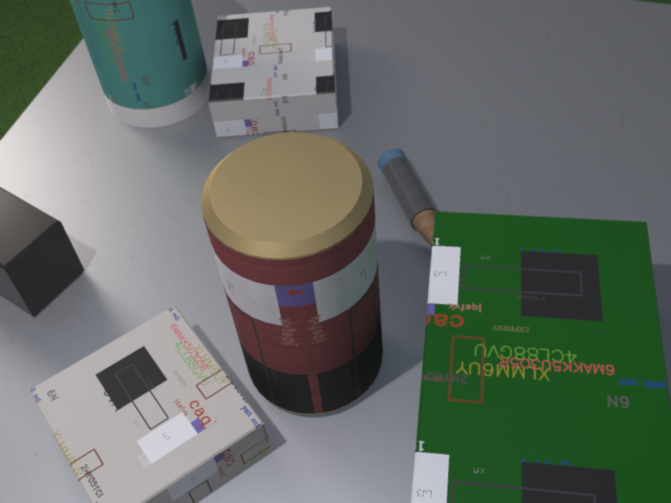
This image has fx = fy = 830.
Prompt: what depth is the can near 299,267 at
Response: 11.9 inches.

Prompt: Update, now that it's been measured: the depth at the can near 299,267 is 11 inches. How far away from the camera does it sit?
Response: 11 inches.

